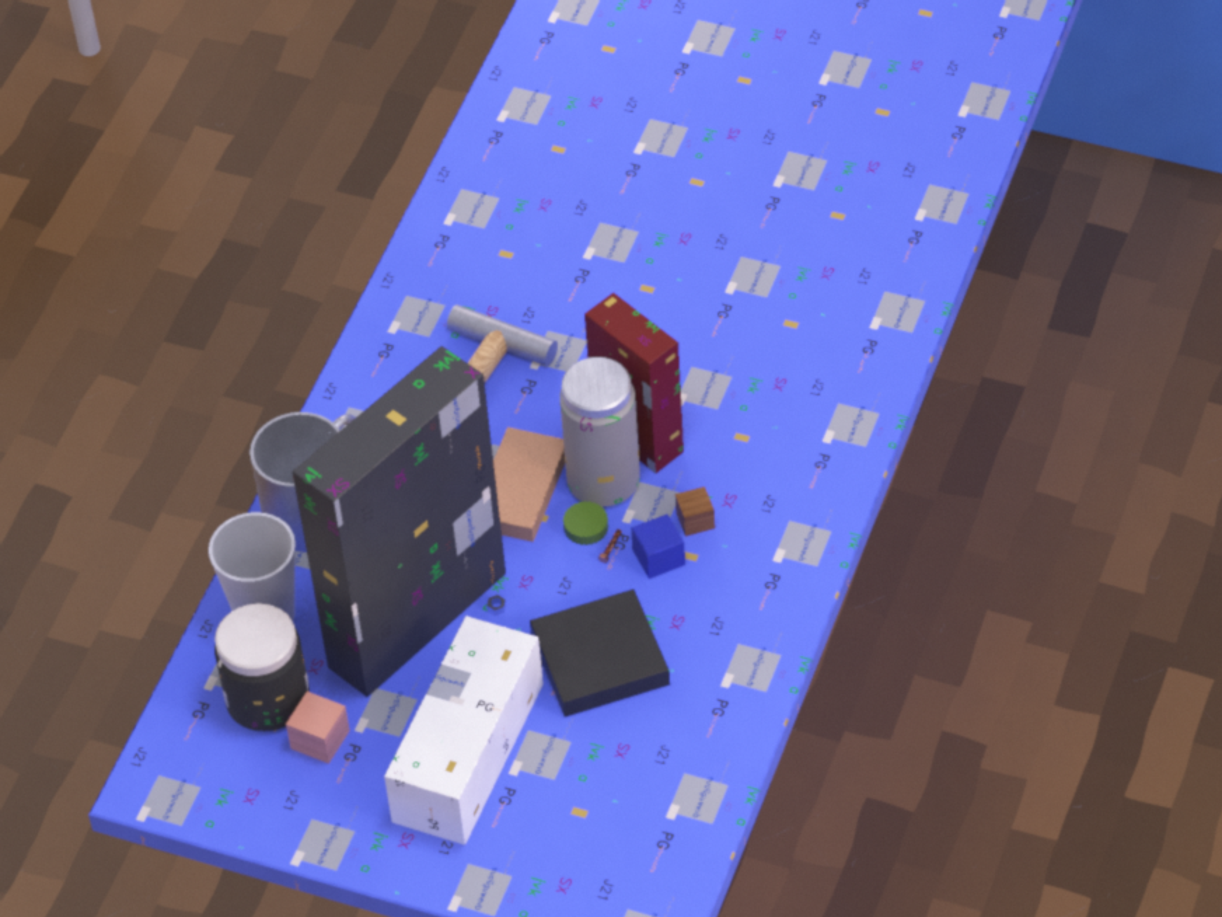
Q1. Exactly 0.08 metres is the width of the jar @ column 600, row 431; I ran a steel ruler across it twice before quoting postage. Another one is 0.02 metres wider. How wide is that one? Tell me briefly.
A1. It works out to 0.1 metres.

